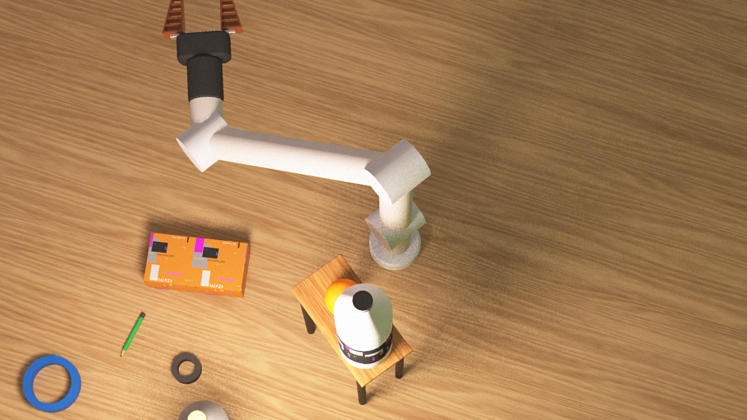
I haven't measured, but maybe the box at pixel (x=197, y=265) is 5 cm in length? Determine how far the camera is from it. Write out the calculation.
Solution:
Physical size ≈ 18.6 cm
Edge pixels: (147, 259), (247, 270)
Size in the image = √((247 − 147)² + (270 − 259)²) = 101 px
Focal length ≈ 1450 px
Depth = focal length × physical size / size in the image = 1450 × 18.6 / 101 = 267.0 cm
